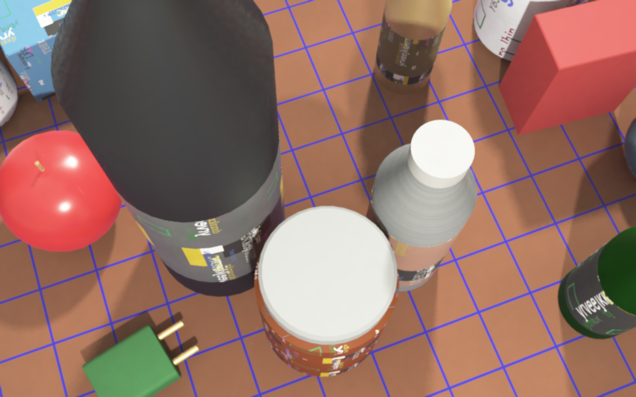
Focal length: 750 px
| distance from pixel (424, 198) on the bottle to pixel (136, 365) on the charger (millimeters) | 216 |
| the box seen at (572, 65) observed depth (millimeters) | 458 |
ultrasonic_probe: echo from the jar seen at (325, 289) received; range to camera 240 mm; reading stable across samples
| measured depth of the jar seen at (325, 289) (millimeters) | 240 |
